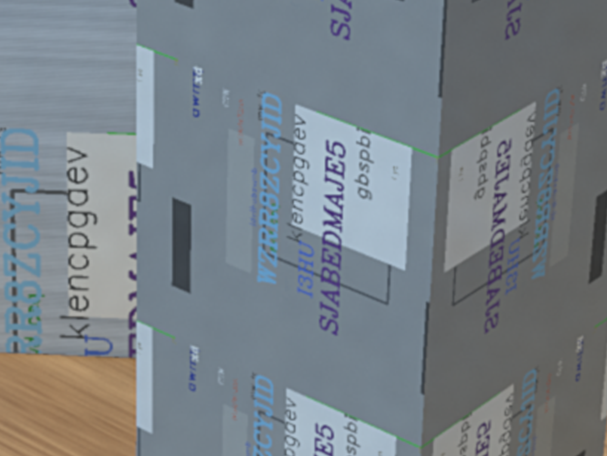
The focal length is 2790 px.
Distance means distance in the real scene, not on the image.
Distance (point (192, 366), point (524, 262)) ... 75 millimeters
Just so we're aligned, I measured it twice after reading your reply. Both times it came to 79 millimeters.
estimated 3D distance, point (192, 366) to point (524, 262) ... 79 millimeters
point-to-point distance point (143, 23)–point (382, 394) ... 92 millimeters
